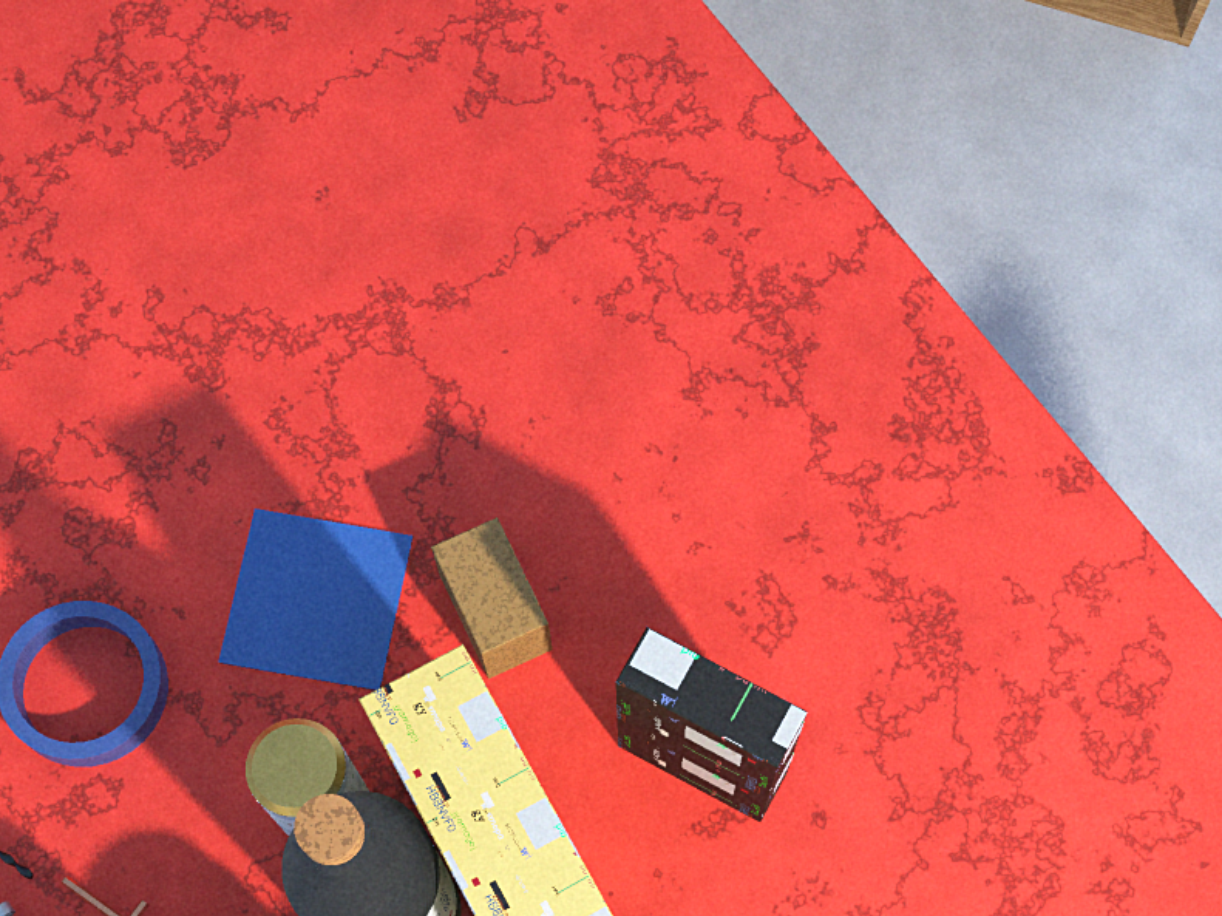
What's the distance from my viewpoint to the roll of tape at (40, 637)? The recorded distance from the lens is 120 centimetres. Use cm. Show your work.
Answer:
Depth = 120.0 cm (from the question)
No estimate is needed, so the answer is 120.0 cm.
